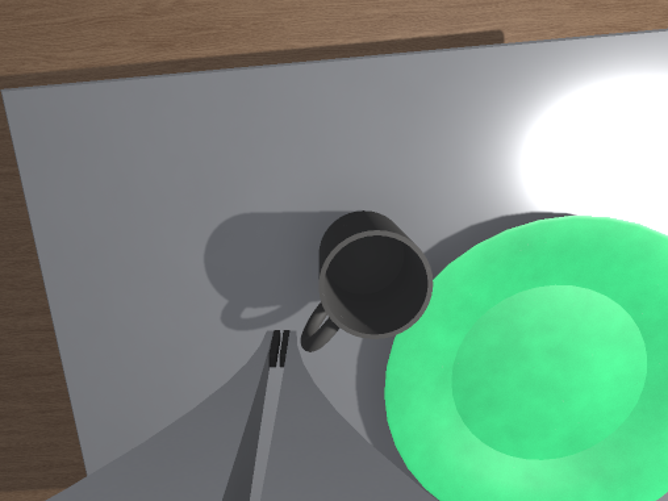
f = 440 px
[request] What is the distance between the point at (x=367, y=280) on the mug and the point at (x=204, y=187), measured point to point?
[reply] 5.6 inches
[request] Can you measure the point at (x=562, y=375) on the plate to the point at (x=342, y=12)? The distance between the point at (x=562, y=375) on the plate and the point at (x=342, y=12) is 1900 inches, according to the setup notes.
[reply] About 37.6 inches, going by the photo. Is 1900 inches a typo?
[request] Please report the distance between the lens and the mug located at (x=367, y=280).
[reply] 13.4 inches
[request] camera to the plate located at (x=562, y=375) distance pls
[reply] 14.4 inches
